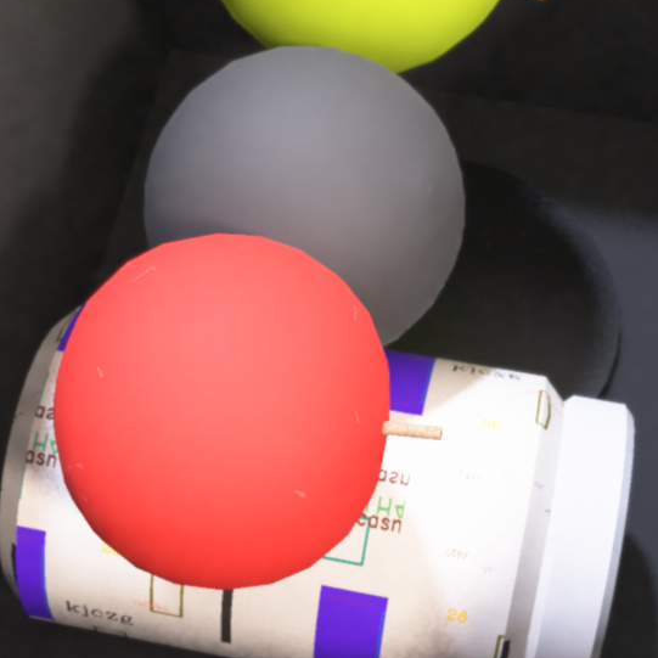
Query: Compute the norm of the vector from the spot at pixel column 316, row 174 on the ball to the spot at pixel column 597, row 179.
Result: Roughly 17 centimetres
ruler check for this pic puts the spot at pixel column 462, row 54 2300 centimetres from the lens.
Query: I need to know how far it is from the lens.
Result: That 2300 centimetres doesn't fit this picture. I'd estimate 47 centimetres.
